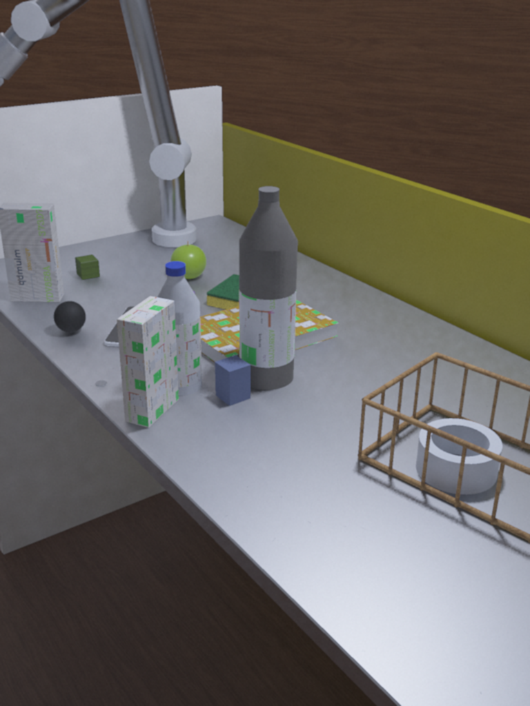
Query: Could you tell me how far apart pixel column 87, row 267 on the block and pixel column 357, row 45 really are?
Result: 3042 millimeters
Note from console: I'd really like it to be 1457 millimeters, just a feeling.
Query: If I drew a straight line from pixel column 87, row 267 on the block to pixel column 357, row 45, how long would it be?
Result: 3042 millimeters
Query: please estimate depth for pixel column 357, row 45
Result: 4210 millimeters
